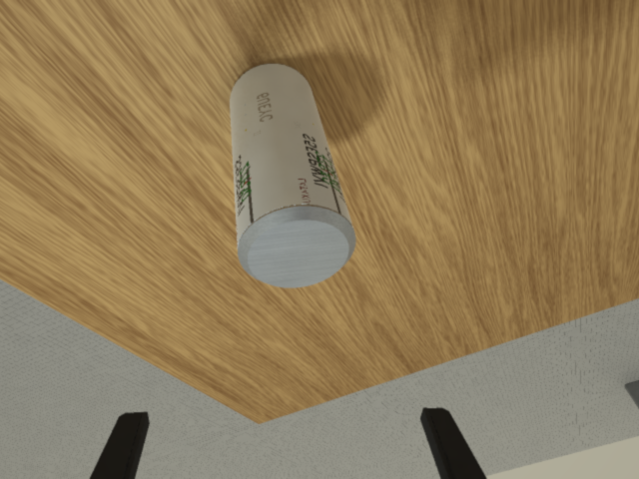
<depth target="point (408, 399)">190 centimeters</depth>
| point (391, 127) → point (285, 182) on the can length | 12 centimeters |
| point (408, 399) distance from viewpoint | 190 centimeters |
